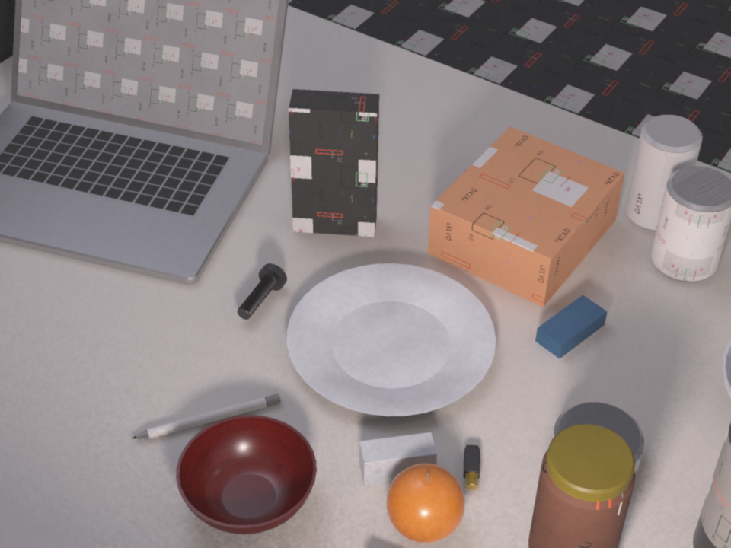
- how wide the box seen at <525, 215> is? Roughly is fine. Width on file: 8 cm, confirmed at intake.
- 8 cm
